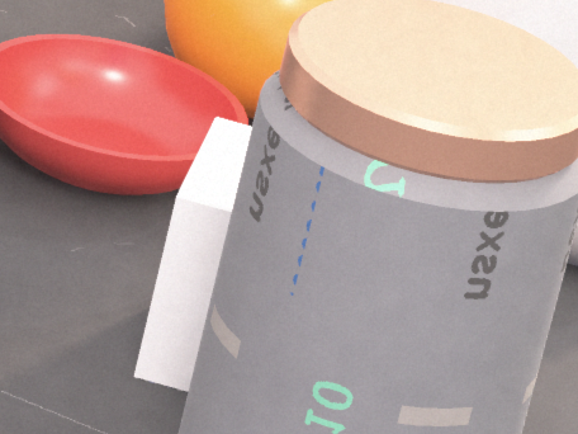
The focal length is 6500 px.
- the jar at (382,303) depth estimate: 1.63 m
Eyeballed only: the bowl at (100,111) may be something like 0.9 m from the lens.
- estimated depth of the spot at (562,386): 1.82 m
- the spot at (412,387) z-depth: 1.64 m
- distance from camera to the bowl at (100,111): 1.9 m
